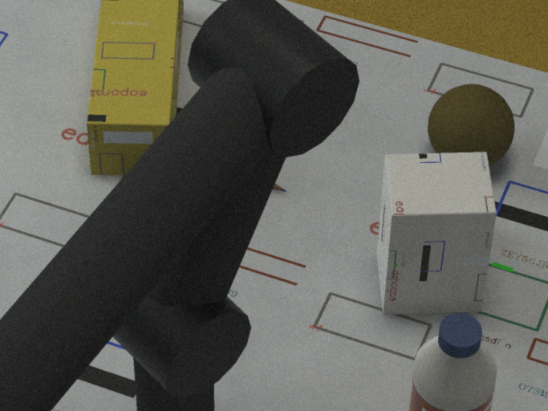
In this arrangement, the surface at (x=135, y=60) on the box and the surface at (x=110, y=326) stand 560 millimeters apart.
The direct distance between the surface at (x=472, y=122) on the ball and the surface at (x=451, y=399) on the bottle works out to 305 millimeters.
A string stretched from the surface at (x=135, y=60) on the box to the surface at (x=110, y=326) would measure 560 millimeters.
